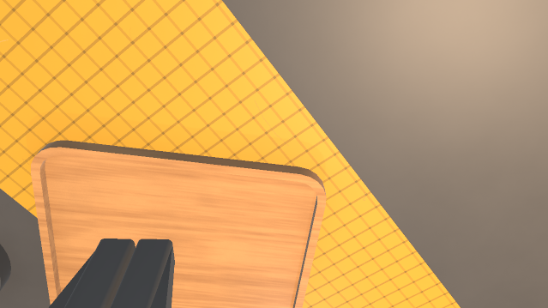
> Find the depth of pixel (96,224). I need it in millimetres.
381 mm
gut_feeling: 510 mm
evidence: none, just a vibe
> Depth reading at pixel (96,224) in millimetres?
381 mm
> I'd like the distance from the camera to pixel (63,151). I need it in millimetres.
338 mm
